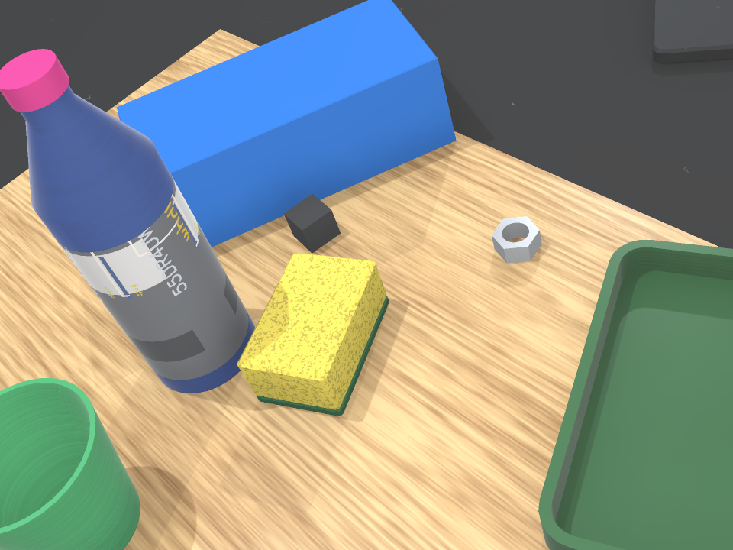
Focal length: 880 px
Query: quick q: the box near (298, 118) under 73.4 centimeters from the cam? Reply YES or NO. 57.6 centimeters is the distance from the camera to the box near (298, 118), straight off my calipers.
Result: YES
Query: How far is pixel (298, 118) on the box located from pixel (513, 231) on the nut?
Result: It comes to 15.9 centimeters.
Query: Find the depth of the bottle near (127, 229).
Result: That's 44 centimeters.
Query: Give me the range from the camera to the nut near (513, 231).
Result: That's 55.5 centimeters.
